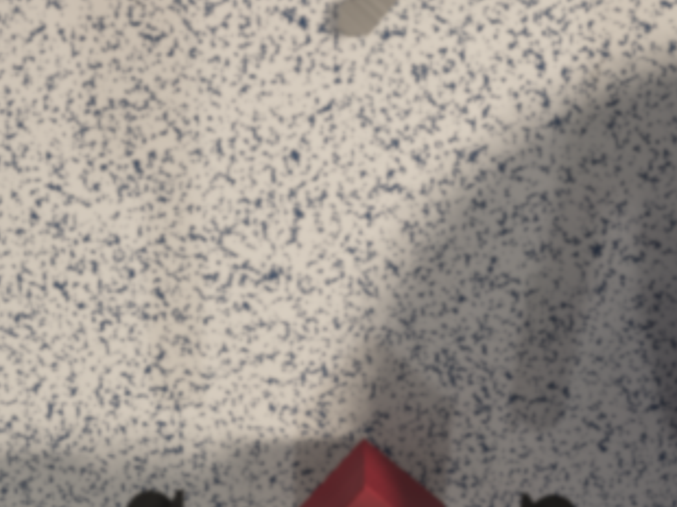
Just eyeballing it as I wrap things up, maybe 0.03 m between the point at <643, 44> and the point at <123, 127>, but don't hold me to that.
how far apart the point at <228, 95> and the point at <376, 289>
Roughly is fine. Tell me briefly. roughly 0.05 m
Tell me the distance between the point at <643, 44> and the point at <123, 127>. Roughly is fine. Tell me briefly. Somewhere around 0.11 m.
